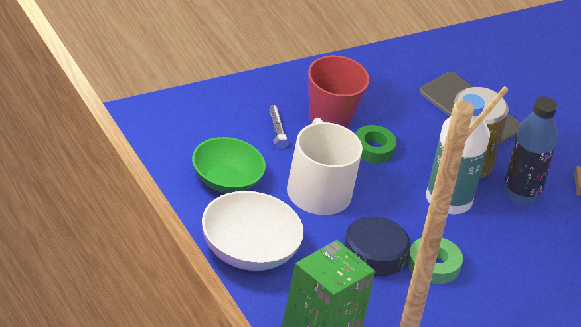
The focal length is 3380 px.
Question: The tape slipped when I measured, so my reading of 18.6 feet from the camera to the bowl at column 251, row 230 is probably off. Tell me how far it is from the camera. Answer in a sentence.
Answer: Relative to the camera, the bowl at column 251, row 230 sits at a depth of 14.6 feet.

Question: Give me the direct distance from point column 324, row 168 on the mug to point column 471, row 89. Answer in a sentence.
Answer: The 3D distance between point column 324, row 168 on the mug and point column 471, row 89 comes to 0.8 feet.

